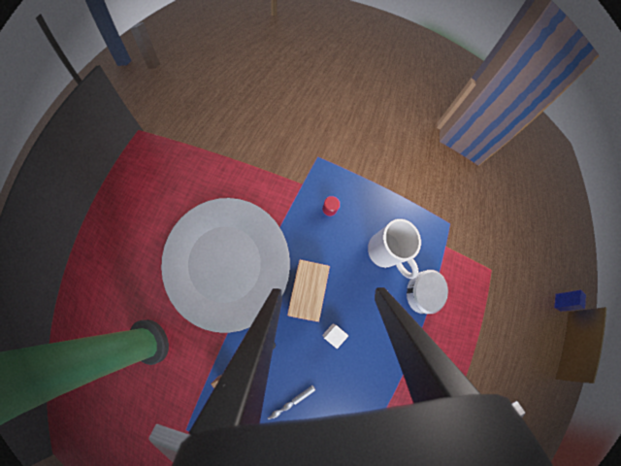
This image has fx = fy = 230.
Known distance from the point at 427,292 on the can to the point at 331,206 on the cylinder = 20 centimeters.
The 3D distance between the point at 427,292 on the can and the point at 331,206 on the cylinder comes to 20 centimeters.
